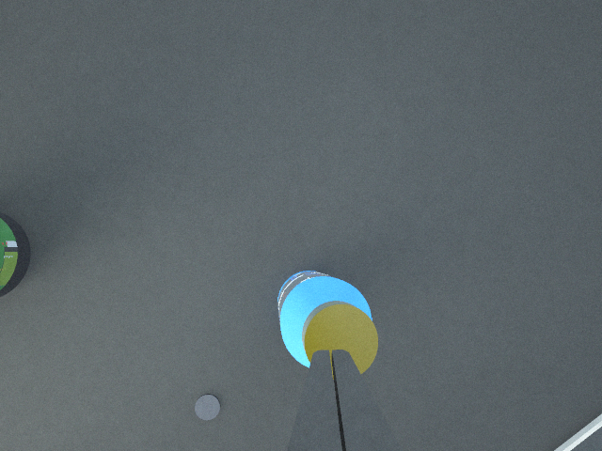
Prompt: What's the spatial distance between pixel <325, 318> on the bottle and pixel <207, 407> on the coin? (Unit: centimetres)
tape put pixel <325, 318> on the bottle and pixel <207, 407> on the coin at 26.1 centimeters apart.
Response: 26.1 centimeters

